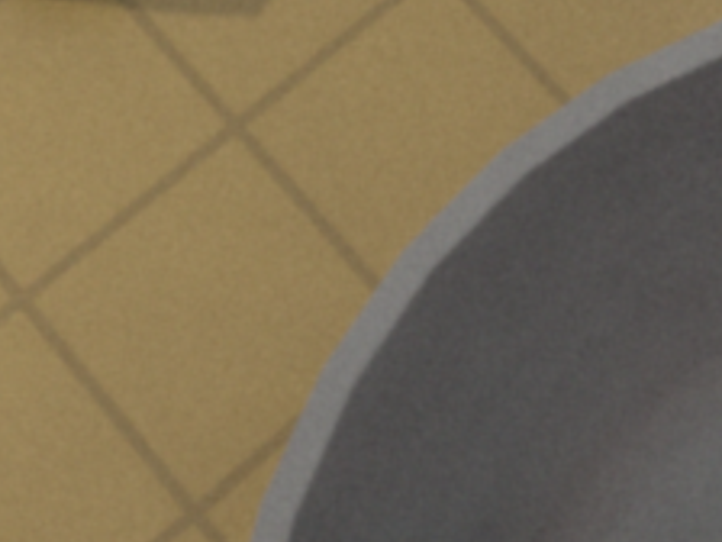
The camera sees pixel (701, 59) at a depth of 109 millimeters.
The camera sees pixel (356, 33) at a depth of 153 millimeters.
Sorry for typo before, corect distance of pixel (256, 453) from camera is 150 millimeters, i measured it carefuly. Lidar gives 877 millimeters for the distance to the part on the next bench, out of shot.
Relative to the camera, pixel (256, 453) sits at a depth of 150 millimeters.
